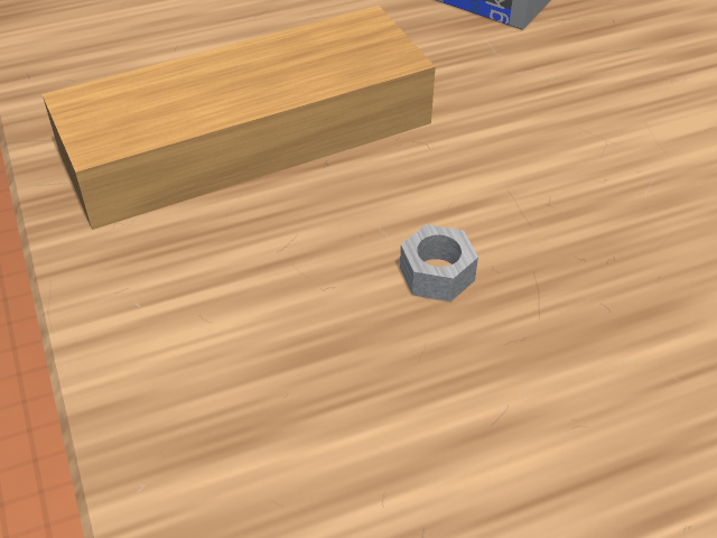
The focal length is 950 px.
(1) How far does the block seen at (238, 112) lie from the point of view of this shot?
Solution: Somewhere near 241 millimetres.
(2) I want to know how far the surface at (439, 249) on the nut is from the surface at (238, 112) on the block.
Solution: roughly 62 millimetres
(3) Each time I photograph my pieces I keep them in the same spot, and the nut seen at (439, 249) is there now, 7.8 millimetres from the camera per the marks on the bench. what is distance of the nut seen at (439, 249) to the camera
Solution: That 7.8 millimetres doesn't fit this picture. I'd estimate 230 millimetres.
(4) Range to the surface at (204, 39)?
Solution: 297 millimetres from the camera.
